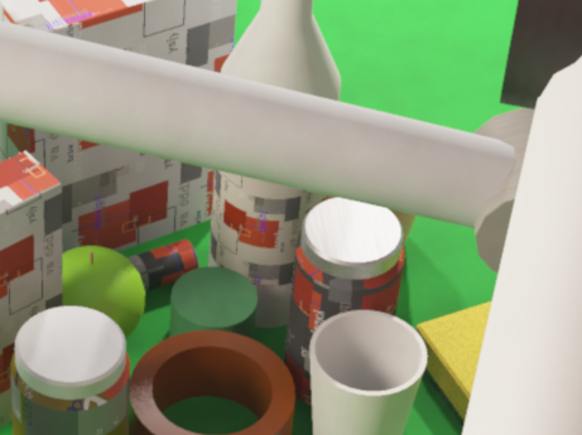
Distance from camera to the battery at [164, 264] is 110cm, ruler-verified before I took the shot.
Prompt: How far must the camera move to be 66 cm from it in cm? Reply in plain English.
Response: It works out to 44 cm.

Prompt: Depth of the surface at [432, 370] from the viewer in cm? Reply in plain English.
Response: 106.9 cm.

